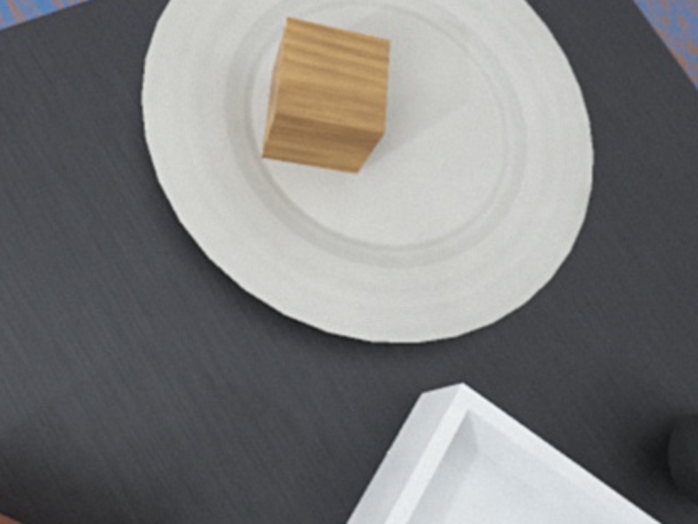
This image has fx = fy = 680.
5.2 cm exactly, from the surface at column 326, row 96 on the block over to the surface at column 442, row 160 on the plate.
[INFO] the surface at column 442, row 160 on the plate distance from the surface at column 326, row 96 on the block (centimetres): 5.2
